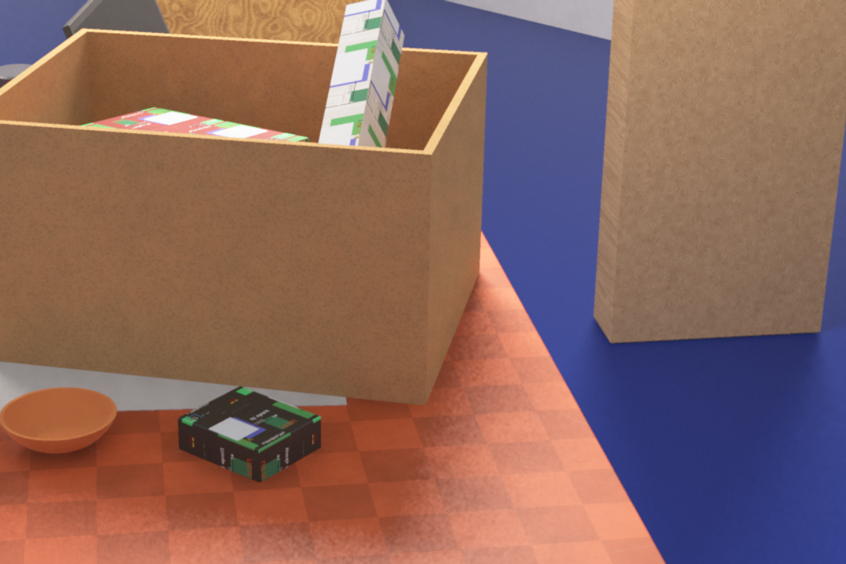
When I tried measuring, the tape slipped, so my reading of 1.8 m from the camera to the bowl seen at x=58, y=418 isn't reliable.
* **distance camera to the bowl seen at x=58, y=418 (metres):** 1.46
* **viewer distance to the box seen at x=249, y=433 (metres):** 1.38
